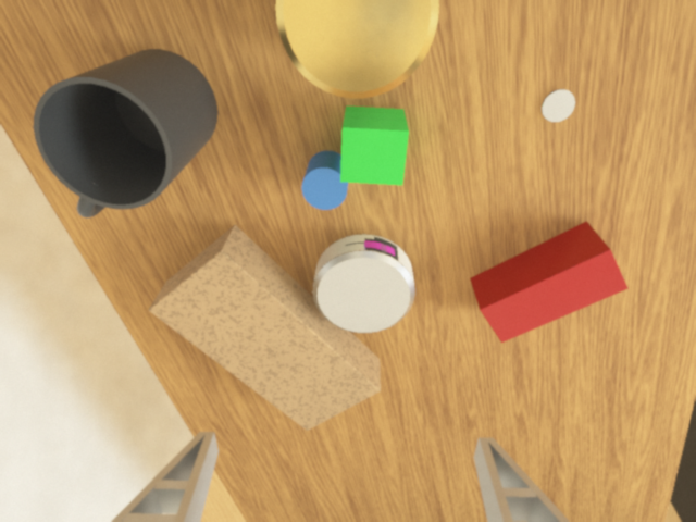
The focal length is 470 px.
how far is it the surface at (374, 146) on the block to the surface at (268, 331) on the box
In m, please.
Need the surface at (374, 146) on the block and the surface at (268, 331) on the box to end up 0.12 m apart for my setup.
I'd say 0.19 m.

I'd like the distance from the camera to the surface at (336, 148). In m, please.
That's 0.36 m.

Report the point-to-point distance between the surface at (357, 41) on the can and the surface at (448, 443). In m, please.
About 0.46 m, straight-line.

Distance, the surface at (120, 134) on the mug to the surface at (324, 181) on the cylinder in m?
It's about 0.15 m.

